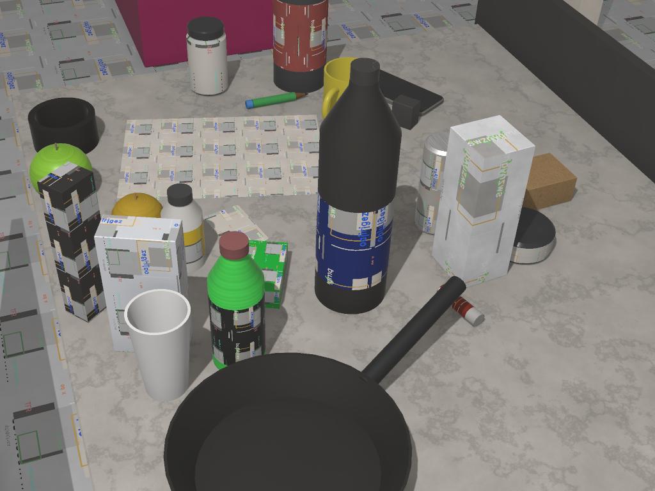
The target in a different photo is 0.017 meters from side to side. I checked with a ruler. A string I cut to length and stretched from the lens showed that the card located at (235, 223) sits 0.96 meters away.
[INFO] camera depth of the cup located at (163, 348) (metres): 0.72
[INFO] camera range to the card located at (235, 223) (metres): 0.96
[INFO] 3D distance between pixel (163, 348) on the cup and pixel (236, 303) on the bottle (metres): 0.07
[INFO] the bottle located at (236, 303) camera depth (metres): 0.73
